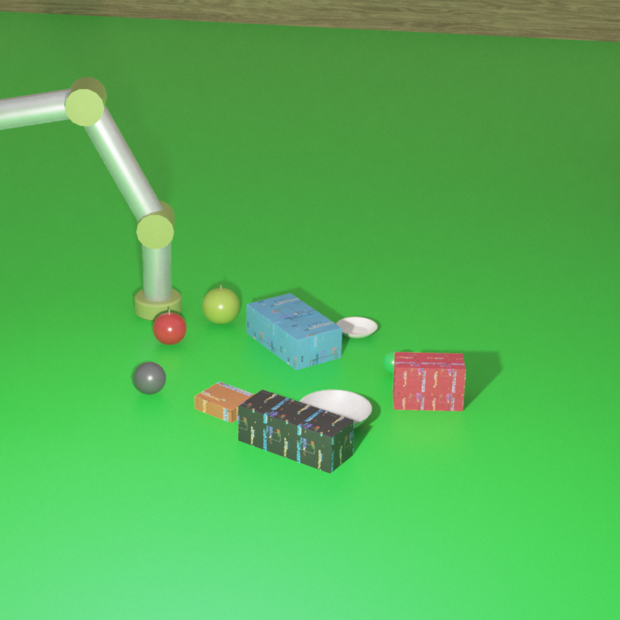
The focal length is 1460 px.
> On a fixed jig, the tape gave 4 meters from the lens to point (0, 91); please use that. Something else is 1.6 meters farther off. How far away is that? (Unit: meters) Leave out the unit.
5.6
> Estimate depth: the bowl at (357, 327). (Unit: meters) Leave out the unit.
2.71
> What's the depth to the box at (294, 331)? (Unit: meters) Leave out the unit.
2.56
